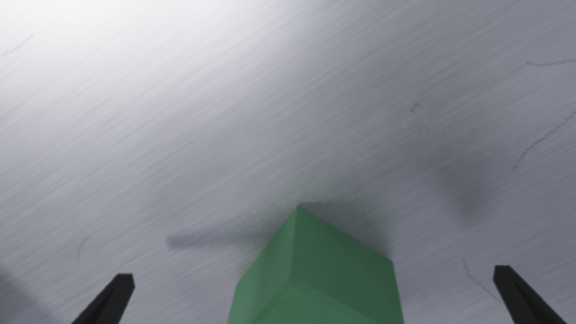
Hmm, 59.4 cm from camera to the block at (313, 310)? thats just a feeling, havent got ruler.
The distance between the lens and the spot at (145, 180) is 16.4 cm.
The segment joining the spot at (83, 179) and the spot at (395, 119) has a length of 9.7 cm.
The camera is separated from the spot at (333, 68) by 14.4 cm.
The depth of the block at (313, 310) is 13.4 cm.
